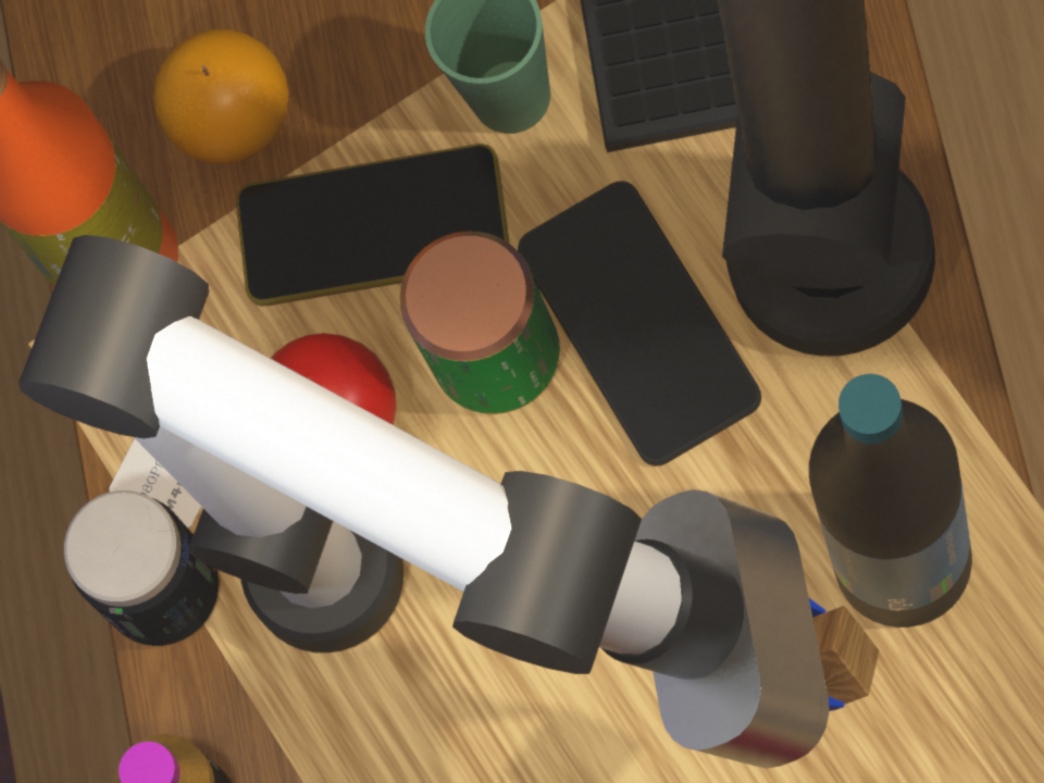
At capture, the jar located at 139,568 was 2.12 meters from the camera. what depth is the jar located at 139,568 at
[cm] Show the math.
Depth = 212.0 cm, as given
Answer: 212.0 cm
